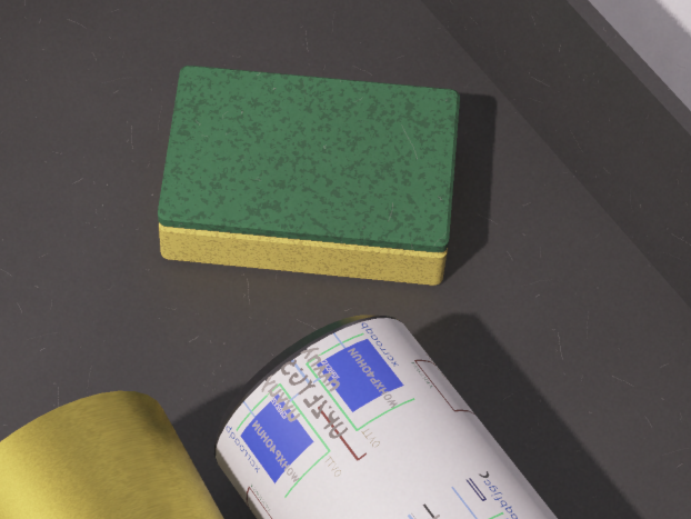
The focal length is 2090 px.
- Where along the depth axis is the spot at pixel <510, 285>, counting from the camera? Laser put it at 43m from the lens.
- Roughly 0.655m. The 43m figure must have the wrong number or unit.
